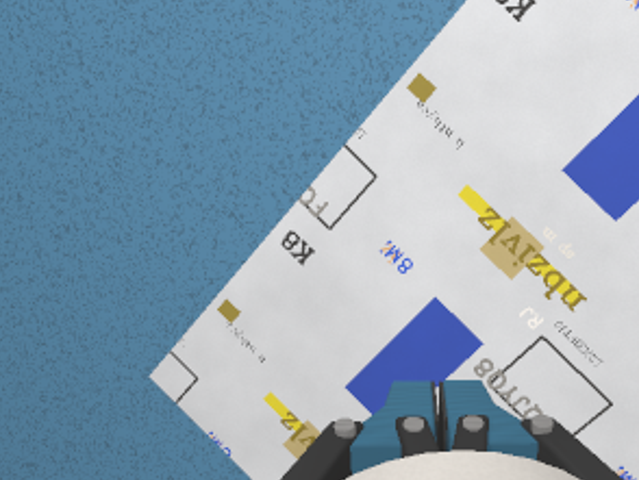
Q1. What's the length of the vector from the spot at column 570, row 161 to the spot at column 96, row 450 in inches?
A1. 11.1

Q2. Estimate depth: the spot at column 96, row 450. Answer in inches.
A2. 14.3

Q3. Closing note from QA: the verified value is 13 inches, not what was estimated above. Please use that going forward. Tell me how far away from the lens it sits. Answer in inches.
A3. 13

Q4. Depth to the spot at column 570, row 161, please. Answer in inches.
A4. 8.9

